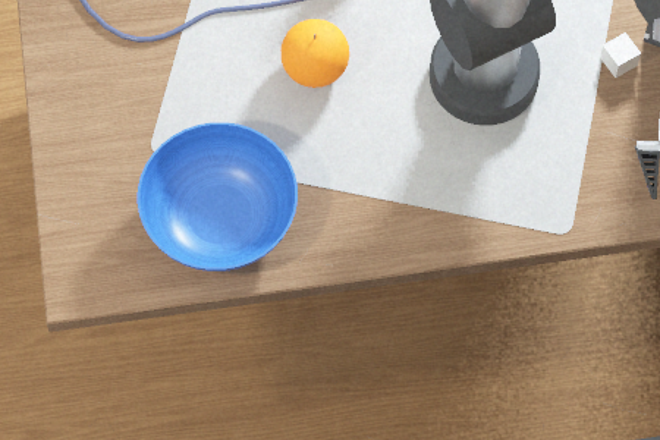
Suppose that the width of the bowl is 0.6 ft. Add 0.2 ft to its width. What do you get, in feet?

0.8

